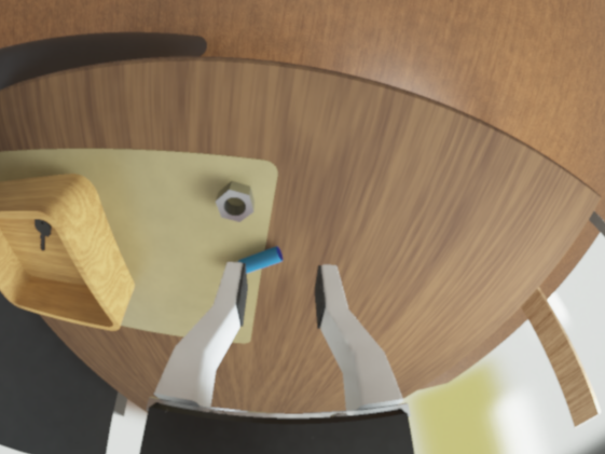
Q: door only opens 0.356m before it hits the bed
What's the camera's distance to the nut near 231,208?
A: about 0.199m
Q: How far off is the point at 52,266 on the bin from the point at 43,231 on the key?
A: about 0.069m
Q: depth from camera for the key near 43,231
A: about 0.186m
